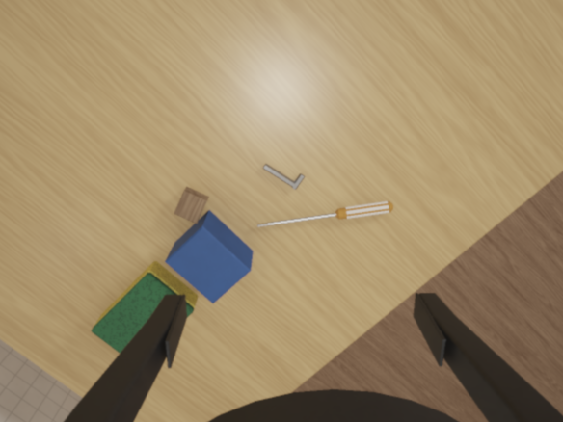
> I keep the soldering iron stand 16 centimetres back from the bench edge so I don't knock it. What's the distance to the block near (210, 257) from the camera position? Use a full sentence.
The distance between the lens and the block near (210, 257) is 42.3 centimetres.
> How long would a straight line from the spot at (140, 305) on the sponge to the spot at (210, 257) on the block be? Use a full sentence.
A string stretched from the spot at (140, 305) on the sponge to the spot at (210, 257) on the block would measure 9.4 centimetres.
